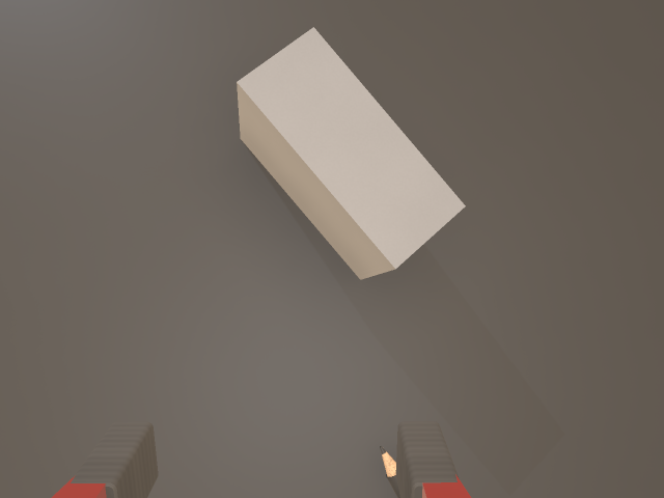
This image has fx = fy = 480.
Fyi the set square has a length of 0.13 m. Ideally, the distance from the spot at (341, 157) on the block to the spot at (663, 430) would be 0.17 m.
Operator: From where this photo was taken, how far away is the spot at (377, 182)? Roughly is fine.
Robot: about 0.17 m
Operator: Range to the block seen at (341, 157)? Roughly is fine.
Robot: about 0.17 m
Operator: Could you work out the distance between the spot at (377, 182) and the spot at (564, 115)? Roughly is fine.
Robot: about 0.14 m
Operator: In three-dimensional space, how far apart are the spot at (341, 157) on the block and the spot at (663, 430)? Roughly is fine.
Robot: about 0.21 m
